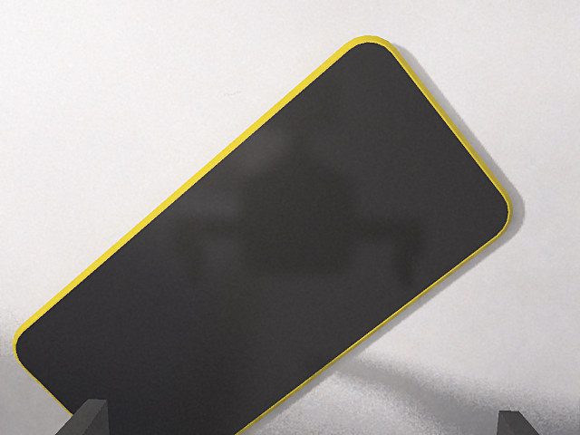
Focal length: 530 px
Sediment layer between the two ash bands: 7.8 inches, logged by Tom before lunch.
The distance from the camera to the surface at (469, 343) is 6.7 inches.
